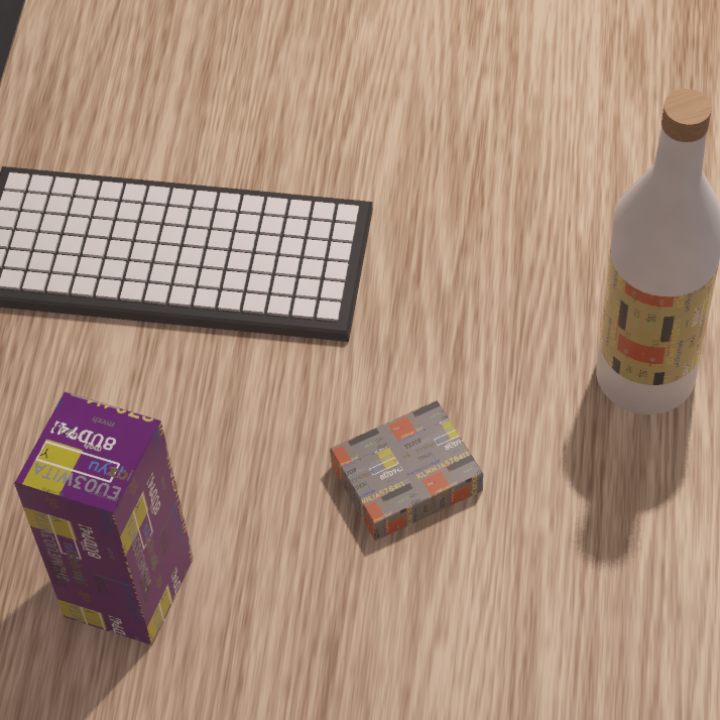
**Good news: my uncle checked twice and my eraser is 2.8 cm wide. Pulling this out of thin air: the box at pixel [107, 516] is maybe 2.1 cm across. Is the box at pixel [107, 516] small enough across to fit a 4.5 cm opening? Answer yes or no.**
No.

